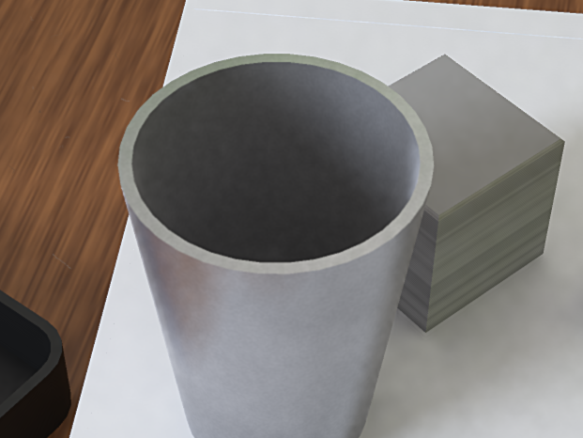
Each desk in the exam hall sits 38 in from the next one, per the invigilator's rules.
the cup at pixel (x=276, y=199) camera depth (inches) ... 14.6
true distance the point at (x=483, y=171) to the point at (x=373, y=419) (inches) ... 2.8
